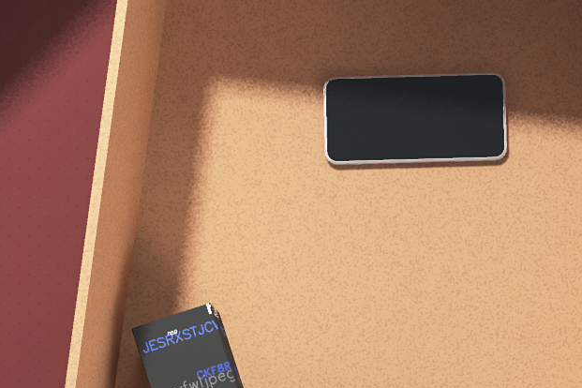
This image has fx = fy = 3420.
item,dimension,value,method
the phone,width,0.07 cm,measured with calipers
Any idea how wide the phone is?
About 0.07 metres, going by the photo. Is 0.07 cm a typo?

